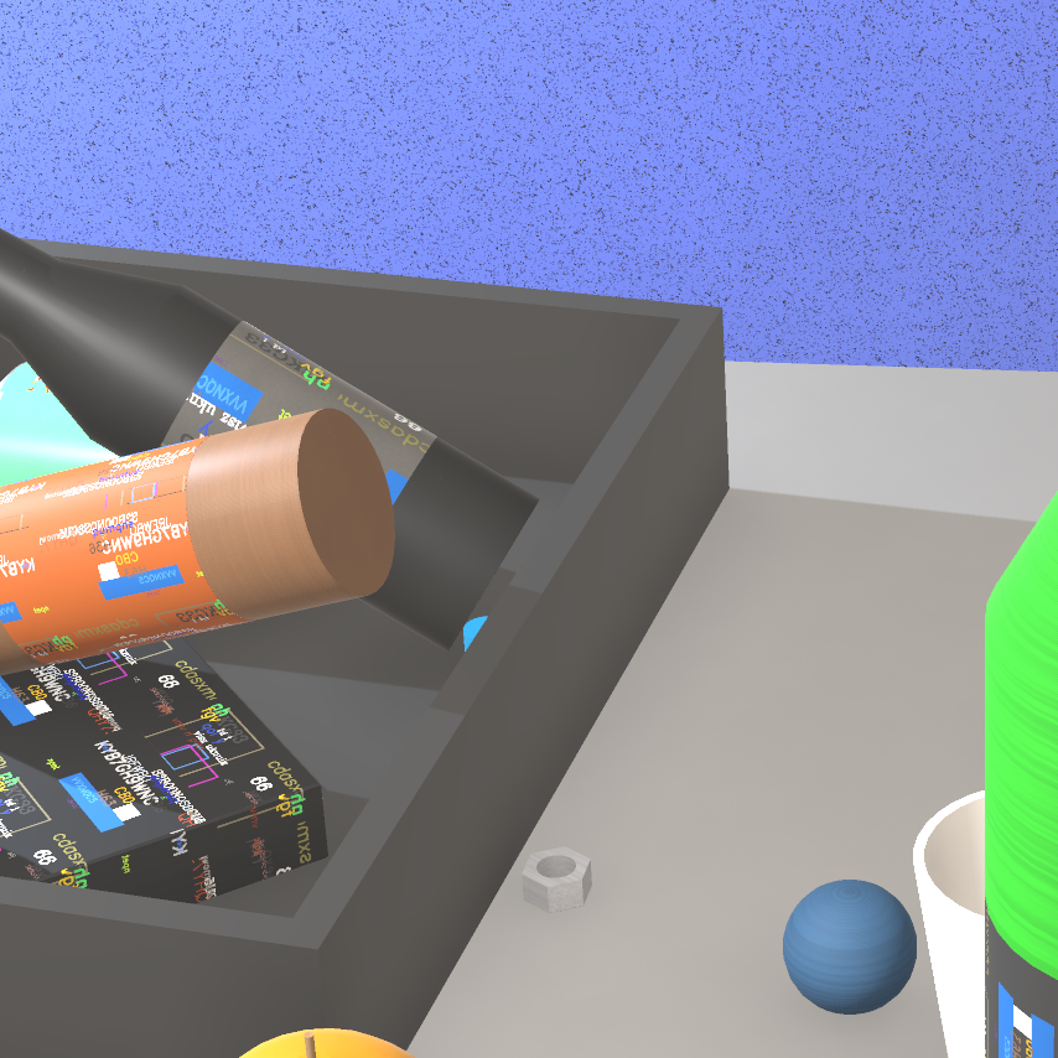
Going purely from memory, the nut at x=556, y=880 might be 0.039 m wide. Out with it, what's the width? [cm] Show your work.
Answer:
Distance ≈ 117.5 cm
Edge pixels: (523, 882), (591, 877)
Apparent span = √((591 − 523)² + (882 − 877)²) = 68 px
Focal length ≈ 3800 px
Actual span = distance × apparent span / focal length = 117.5 × 68 / 3800 = 2.1 cm
